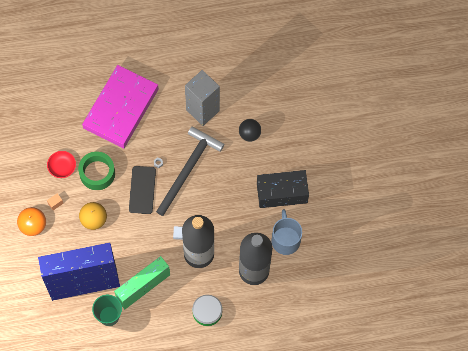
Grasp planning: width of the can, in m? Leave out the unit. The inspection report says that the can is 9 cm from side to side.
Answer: 0.09
